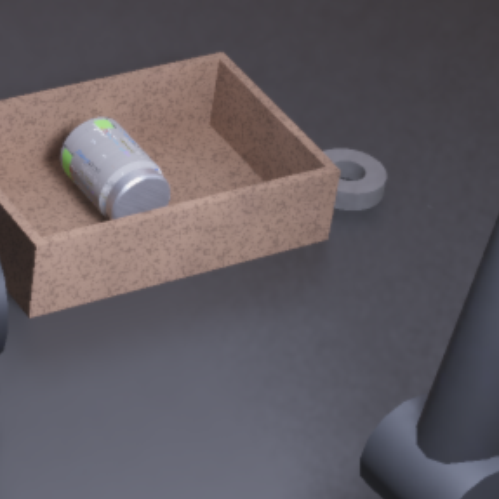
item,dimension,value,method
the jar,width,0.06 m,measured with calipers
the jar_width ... 0.06 m
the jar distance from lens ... 2.24 m
